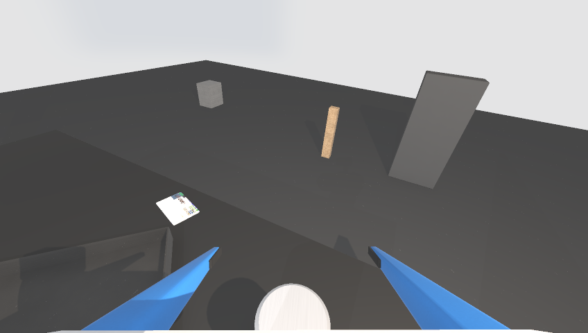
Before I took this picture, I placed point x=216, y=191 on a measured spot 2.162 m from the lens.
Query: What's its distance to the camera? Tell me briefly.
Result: The depth is 2.162 m.
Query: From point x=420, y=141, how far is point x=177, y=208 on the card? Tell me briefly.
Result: 2.299 m
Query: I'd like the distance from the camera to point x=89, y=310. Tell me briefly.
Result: 0.41 m from the camera.
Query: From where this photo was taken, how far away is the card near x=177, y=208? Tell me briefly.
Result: Depth: 0.635 m.
